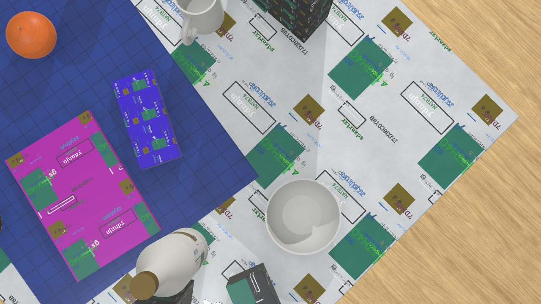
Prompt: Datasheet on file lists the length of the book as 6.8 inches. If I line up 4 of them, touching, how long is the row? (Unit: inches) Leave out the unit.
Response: 27.2

